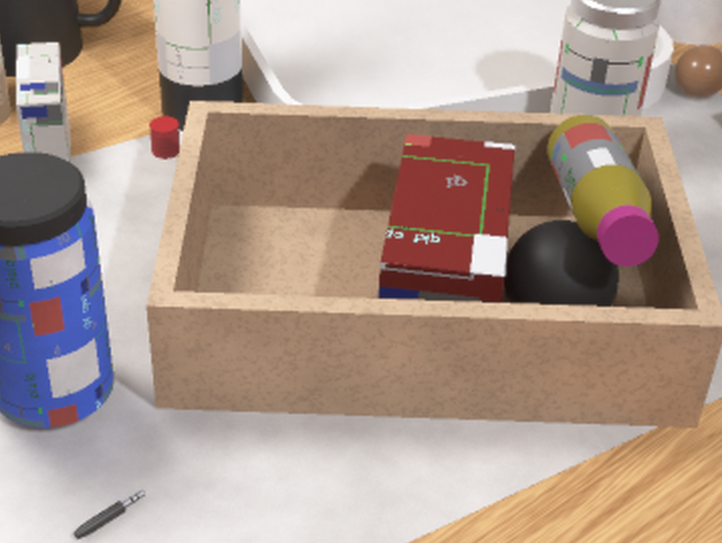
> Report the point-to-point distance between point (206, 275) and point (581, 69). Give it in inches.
Roughly 11.1 in.
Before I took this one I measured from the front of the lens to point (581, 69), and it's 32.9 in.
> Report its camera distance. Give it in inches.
32.9 in.
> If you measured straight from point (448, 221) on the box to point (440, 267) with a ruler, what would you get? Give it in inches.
Roughly 1.6 in.
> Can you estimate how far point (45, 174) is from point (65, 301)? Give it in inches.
Roughly 2.5 in.
